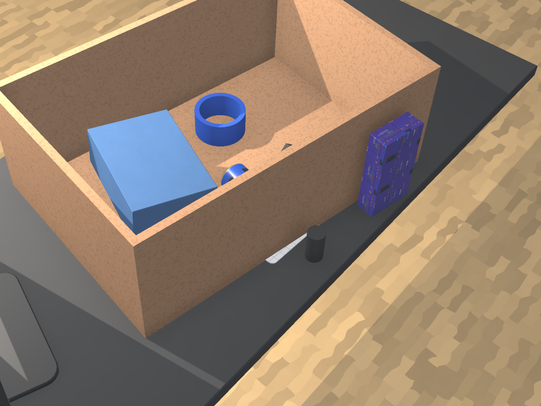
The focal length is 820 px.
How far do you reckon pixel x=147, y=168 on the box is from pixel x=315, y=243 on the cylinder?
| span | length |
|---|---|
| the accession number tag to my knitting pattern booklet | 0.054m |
Just about 0.29m.
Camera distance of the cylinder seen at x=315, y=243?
Roughly 1.3m from the viewpoint.
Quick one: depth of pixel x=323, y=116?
Depth: 1.57m.
